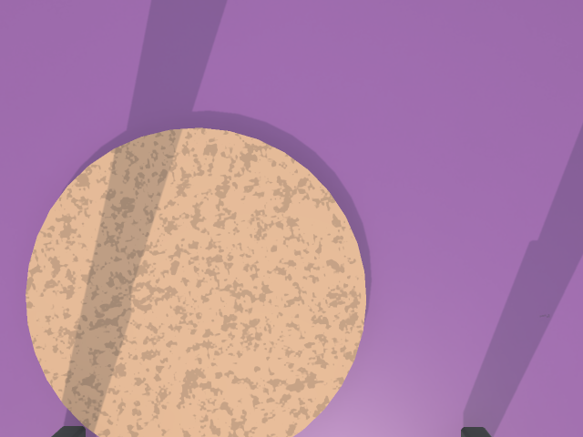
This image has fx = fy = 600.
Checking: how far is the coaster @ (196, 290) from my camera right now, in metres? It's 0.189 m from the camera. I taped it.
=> 0.189 m
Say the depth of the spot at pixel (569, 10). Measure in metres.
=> approximately 0.192 m
